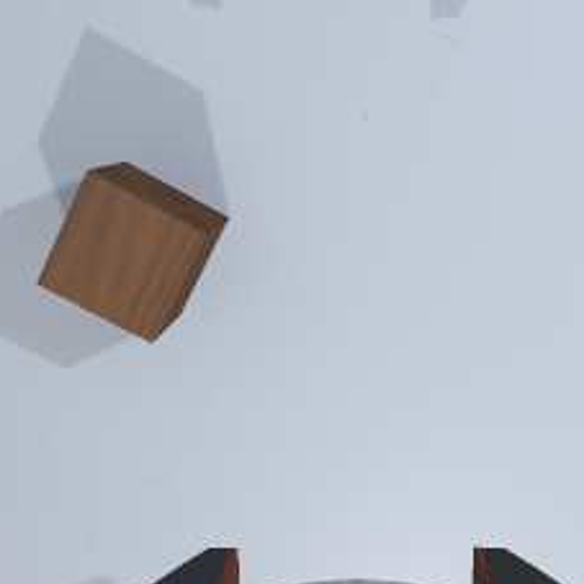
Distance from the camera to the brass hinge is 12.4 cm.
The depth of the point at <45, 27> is 23.4 cm.
